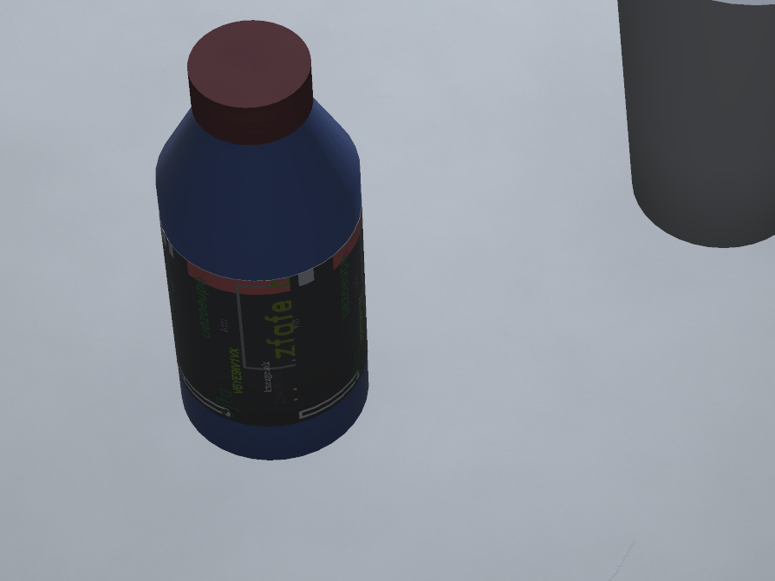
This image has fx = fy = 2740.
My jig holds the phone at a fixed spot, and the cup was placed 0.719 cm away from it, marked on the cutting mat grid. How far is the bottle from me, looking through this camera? 0.675 m
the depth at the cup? Roughly 0.719 m. The 0.719 cm figure must have the wrong number or unit.
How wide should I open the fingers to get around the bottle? 0.051 m
